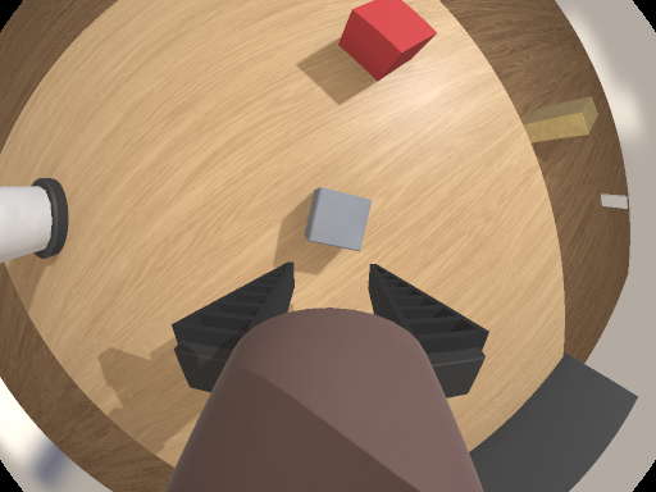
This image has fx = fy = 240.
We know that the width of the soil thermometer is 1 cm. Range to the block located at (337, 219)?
About 16.4 cm from the camera.
